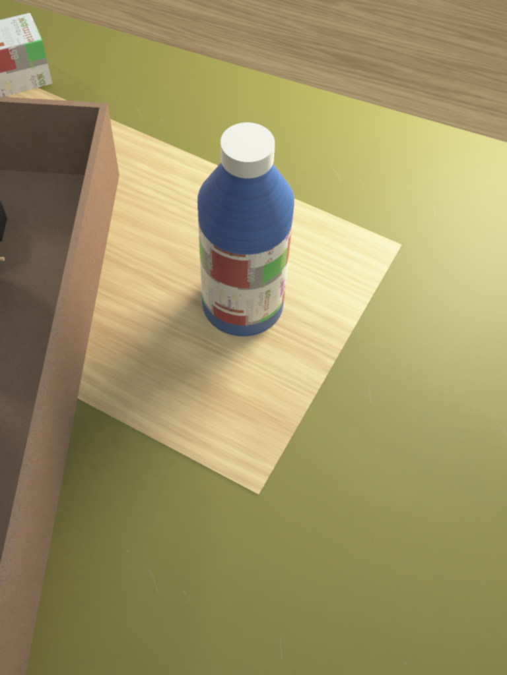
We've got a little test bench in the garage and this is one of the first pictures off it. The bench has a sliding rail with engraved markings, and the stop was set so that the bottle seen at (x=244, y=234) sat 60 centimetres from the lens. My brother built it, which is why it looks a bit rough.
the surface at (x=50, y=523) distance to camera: 61.8 centimetres
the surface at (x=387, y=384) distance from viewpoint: 70.2 centimetres
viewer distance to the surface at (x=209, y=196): 60.2 centimetres
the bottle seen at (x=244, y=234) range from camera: 60 centimetres
